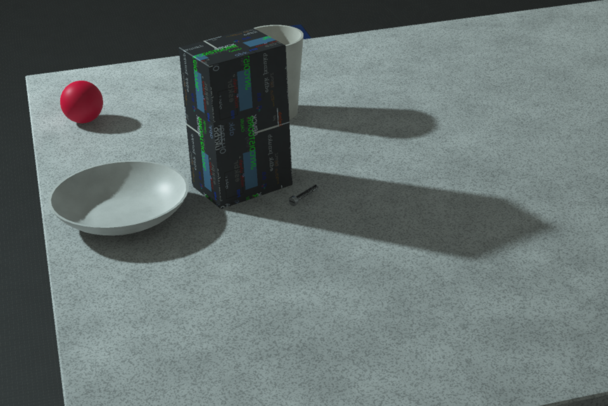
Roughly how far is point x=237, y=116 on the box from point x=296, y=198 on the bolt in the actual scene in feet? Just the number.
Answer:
0.4
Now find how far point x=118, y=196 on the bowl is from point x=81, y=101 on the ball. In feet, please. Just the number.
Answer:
0.7
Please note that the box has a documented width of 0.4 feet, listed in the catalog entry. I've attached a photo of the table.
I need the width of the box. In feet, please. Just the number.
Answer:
0.4
